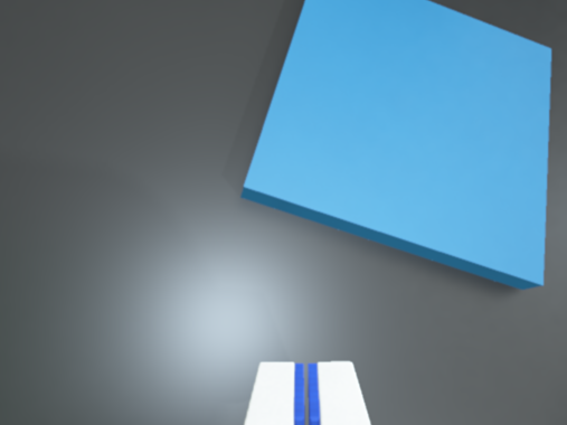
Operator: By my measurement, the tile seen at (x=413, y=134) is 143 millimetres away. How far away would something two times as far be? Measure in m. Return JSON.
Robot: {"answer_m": 0.286}
